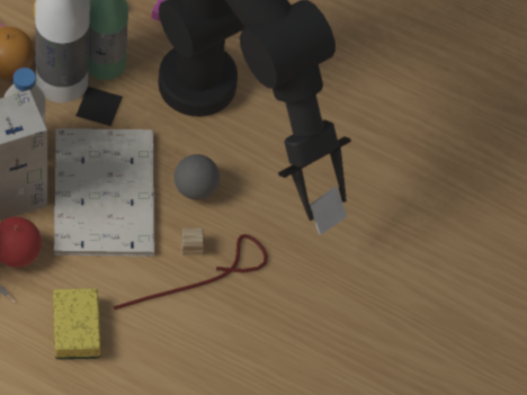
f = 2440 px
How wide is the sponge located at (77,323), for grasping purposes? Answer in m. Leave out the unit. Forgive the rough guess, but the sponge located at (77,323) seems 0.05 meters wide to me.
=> 0.06
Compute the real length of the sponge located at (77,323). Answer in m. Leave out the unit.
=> 0.1
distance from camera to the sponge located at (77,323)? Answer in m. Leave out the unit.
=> 3.31
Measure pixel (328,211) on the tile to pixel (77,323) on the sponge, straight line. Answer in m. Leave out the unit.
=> 0.38
